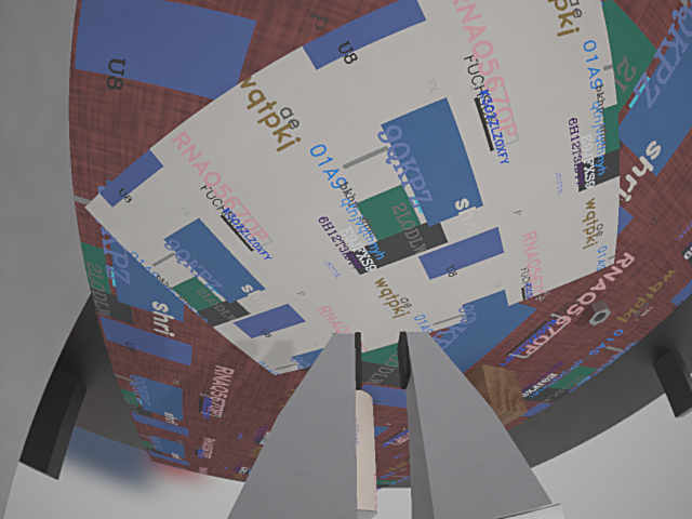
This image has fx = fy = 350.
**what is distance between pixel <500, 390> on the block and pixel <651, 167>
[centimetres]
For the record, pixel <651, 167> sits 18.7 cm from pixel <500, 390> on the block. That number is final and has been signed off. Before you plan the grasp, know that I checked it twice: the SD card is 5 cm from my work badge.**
18.7 cm.

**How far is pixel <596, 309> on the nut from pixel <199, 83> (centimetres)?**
Approx. 26.4 cm.

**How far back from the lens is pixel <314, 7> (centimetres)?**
Approx. 9.7 cm.

